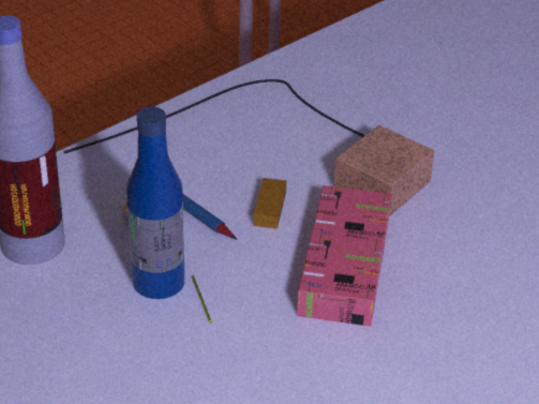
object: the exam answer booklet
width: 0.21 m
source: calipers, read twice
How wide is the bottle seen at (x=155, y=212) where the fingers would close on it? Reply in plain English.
The bottle seen at (x=155, y=212) has a width of 0.06 m.
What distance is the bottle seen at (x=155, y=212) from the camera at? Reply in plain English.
Measured from the camera, the bottle seen at (x=155, y=212) is 1.39 m away.
